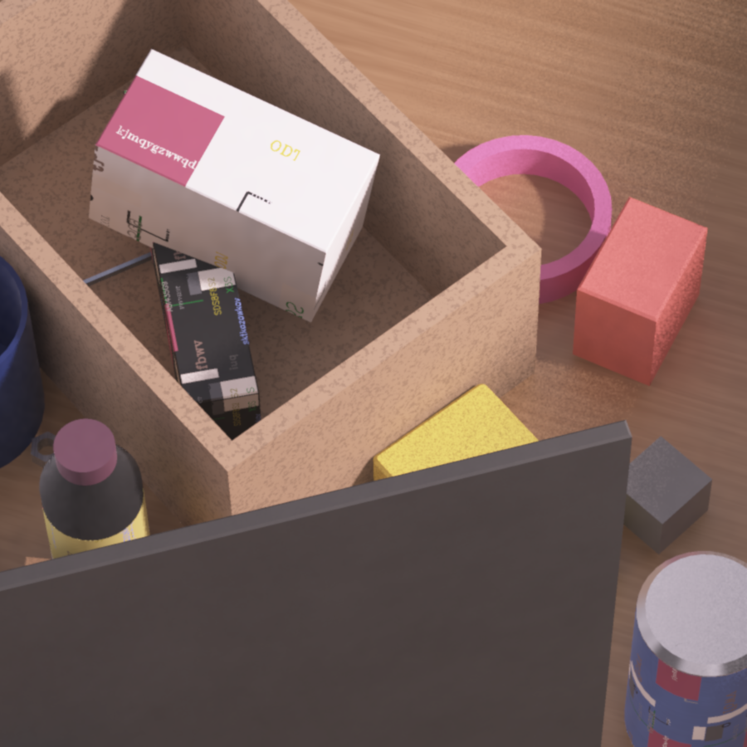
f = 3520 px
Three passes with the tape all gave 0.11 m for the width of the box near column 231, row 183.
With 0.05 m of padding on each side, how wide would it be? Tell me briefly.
It works out to 0.21 m.
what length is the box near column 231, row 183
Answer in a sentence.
The overall length of the box near column 231, row 183 works out to 0.17 m.
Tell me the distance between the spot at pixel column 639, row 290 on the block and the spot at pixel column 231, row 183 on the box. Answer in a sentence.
Going straight from the spot at pixel column 639, row 290 on the block to the spot at pixel column 231, row 183 on the box covers 0.26 m.
